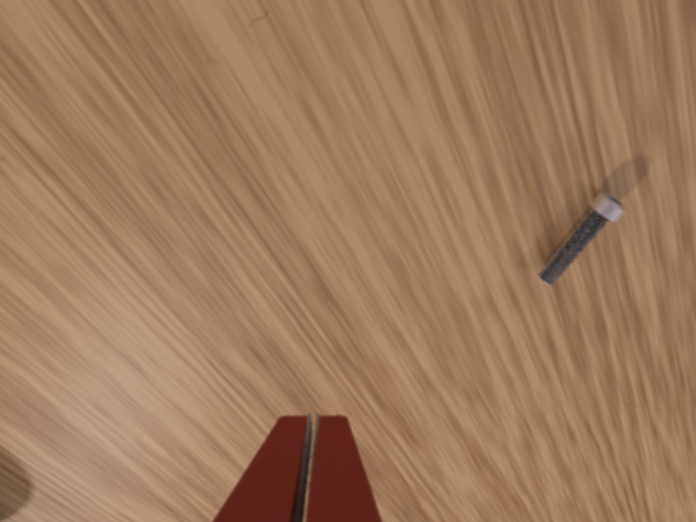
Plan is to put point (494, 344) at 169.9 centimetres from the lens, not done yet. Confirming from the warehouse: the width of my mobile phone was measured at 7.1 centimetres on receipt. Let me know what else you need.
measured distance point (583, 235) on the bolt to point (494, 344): 5.5 centimetres
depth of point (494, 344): 18.6 centimetres
